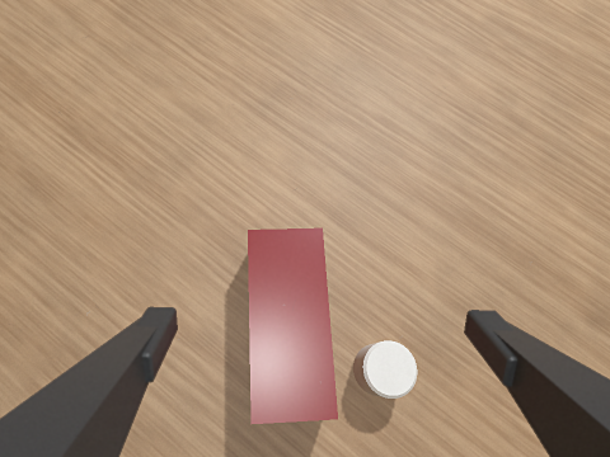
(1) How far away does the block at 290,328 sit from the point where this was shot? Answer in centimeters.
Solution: 20.1cm
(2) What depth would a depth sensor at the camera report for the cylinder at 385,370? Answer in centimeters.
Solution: 21.2cm
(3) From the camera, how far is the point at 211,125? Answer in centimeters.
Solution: 27.9cm
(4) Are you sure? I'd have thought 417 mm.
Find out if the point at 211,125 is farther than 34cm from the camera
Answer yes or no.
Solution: No
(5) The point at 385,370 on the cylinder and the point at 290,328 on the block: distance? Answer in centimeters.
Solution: 5.5cm
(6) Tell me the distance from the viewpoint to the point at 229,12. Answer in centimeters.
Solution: 31.3cm
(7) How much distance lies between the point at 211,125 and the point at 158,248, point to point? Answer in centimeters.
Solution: 9.3cm
